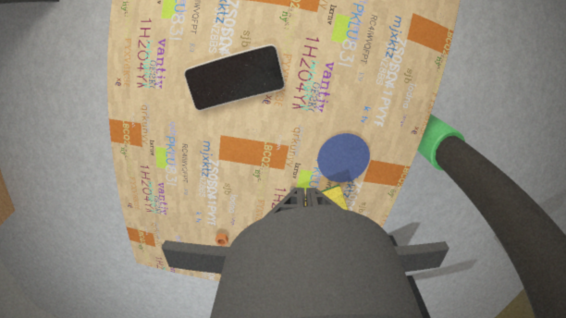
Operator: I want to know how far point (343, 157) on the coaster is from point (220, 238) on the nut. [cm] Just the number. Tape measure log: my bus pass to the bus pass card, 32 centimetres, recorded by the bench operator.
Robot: 31.2
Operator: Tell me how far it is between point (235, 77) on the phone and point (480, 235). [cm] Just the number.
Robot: 249.6
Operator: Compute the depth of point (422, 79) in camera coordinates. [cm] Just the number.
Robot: 39.4
